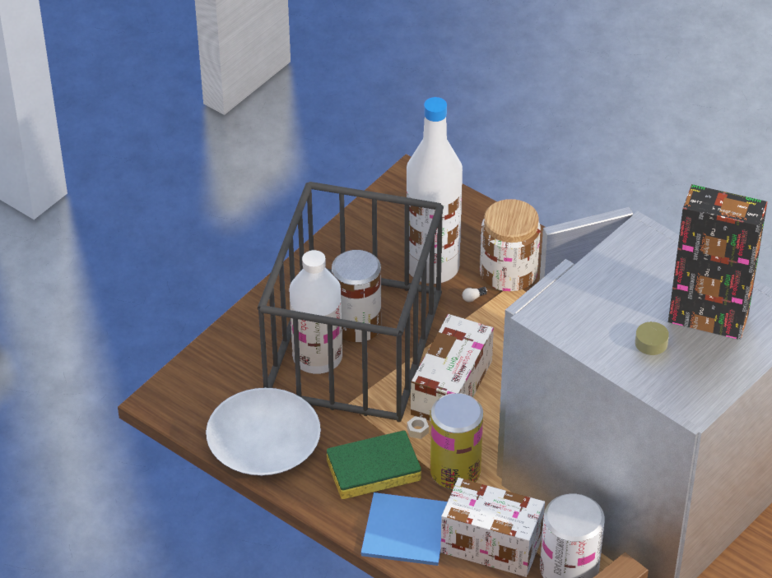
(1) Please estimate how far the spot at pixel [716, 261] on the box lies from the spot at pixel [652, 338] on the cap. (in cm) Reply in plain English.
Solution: The segment joining the spot at pixel [716, 261] on the box and the spot at pixel [652, 338] on the cap has a length of 13 cm.
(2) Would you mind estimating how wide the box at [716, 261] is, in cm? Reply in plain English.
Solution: In reality, the box at [716, 261] is 9 cm wide.
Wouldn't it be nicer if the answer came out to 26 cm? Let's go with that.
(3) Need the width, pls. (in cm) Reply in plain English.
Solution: The box at [716, 261] has a width of 9 cm.
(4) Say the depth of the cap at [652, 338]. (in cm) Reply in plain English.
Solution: The distance from the camera to the cap at [652, 338] is 261 cm.
